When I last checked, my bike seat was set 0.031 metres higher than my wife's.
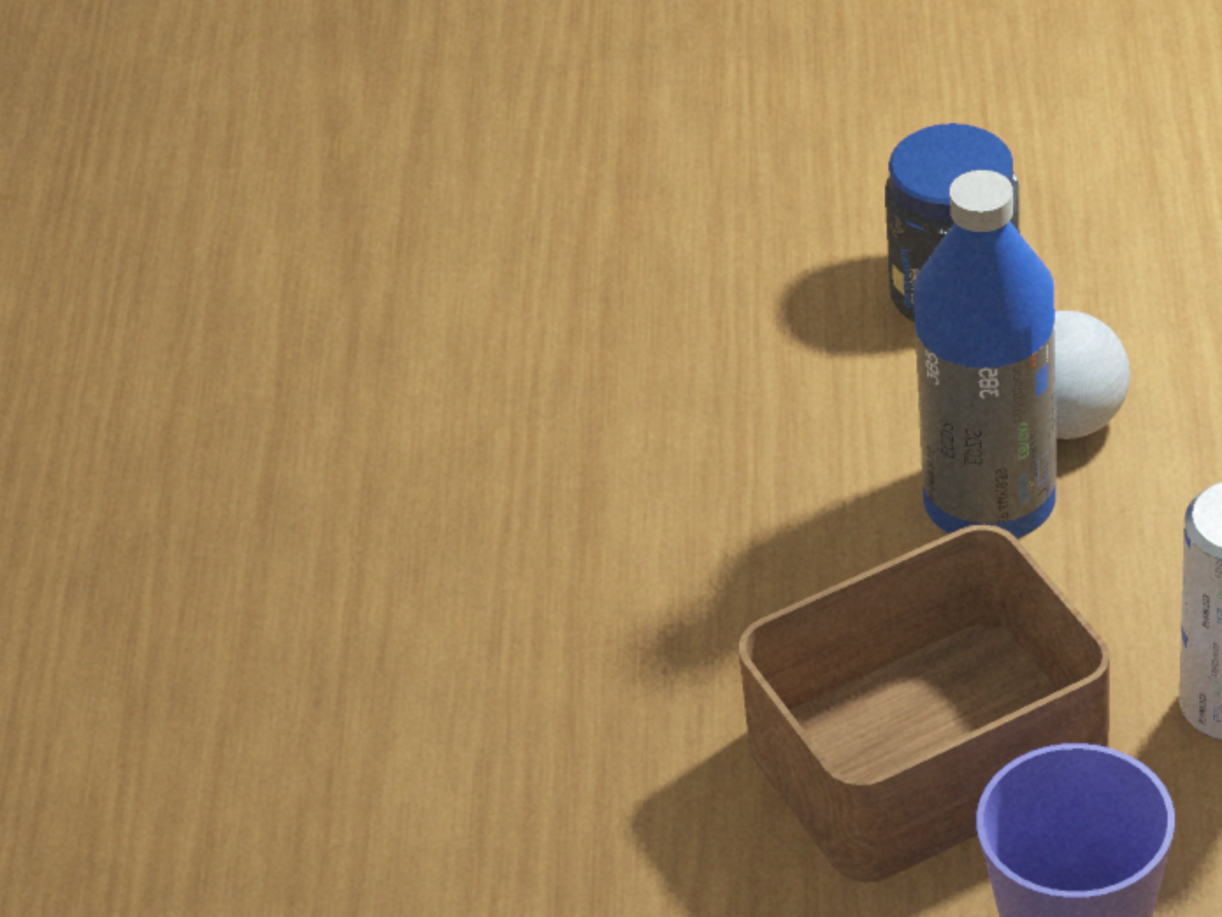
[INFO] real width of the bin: 0.17 metres
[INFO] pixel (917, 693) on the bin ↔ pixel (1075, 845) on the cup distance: 0.15 metres
